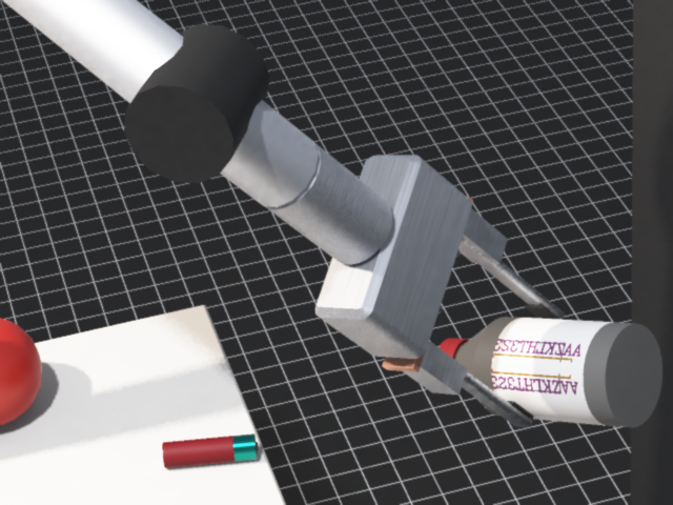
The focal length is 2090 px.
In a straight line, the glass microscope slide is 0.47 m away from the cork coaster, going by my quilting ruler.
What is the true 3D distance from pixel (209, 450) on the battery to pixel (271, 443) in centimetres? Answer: 107.7
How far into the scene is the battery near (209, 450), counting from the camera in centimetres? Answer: 145
